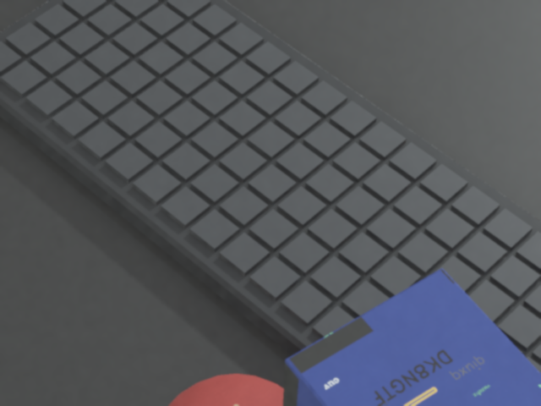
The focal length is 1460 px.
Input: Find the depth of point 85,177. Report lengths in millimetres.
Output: 688 mm
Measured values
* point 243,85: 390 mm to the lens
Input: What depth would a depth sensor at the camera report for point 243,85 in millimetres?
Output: 390 mm
